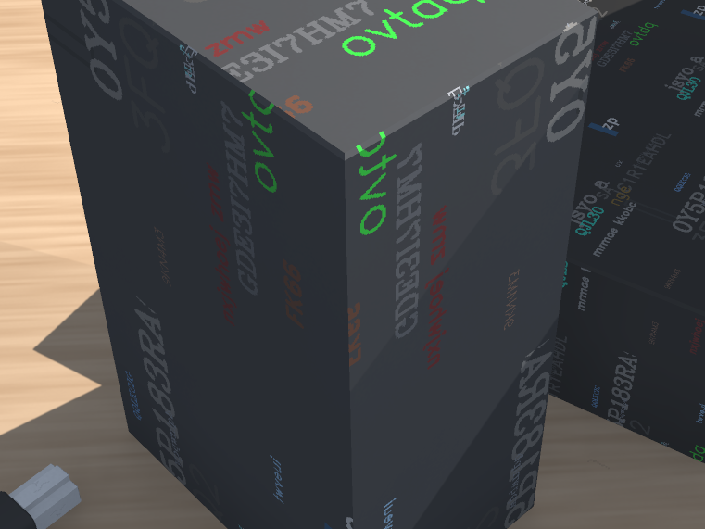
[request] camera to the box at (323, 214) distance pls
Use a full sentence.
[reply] The camera is separated from the box at (323, 214) by 9.3 inches.
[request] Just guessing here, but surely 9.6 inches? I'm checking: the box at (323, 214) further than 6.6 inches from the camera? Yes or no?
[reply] yes
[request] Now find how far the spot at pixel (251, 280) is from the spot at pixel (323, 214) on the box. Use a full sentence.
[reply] The spot at pixel (323, 214) on the box and the spot at pixel (251, 280) are 1.6 inches apart.
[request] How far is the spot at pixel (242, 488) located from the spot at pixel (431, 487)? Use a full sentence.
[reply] The Euclidean distance from the spot at pixel (242, 488) to the spot at pixel (431, 487) measures 2.1 inches.
